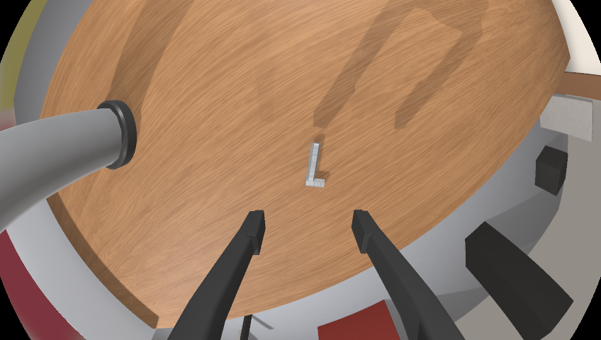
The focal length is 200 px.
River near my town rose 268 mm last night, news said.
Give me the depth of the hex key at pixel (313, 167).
Roughly 193 mm.

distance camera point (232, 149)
Roughly 193 mm.

